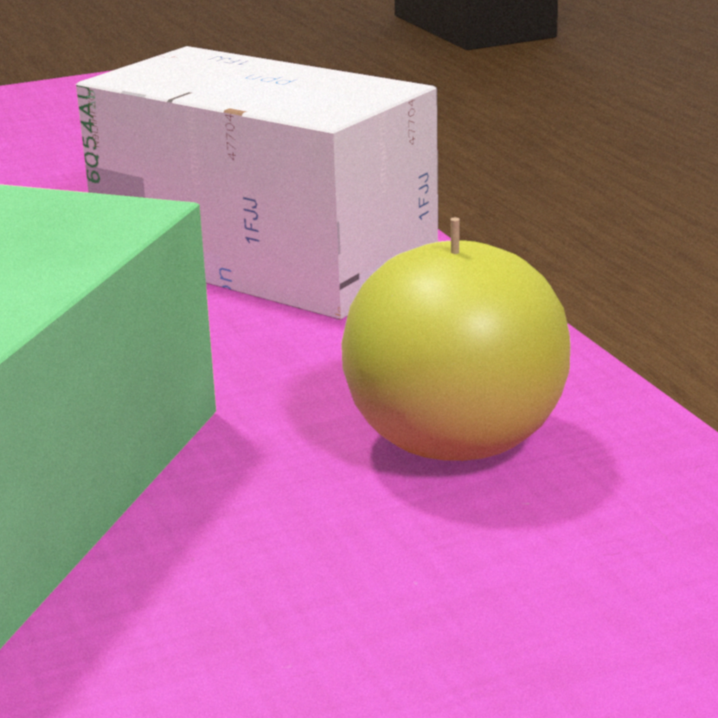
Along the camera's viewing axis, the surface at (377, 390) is 424 mm out.
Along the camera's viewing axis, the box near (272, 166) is 534 mm out.
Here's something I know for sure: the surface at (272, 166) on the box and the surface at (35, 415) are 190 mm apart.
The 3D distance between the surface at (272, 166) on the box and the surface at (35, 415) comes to 190 mm.
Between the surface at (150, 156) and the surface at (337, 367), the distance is 125 mm.
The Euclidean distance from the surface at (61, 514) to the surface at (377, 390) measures 96 mm.
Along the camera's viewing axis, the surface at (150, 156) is 579 mm out.
